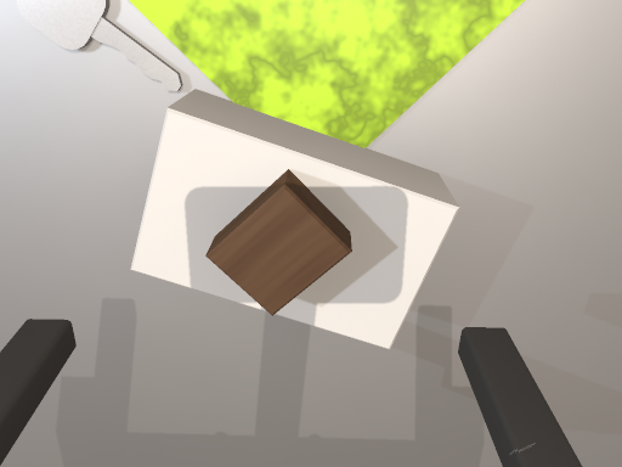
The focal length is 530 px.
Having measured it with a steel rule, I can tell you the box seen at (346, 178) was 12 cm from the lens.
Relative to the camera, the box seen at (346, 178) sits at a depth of 12 cm.
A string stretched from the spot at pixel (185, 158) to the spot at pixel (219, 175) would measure 0.8 cm.
